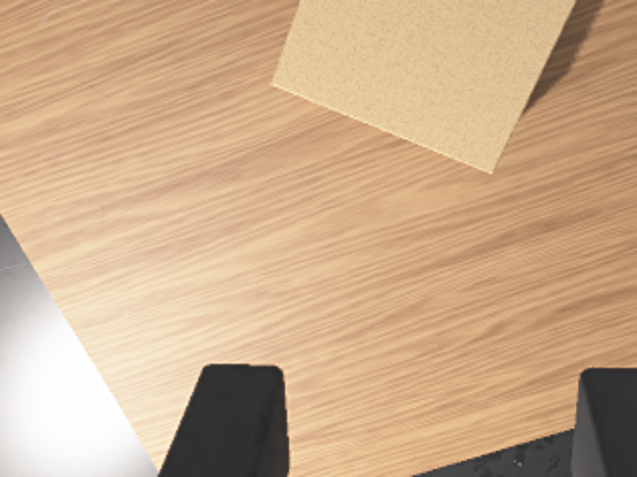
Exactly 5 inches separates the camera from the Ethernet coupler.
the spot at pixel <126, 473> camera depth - 19.6 inches
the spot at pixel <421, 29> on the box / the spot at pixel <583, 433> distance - 10.1 inches
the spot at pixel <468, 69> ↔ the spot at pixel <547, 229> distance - 3.8 inches
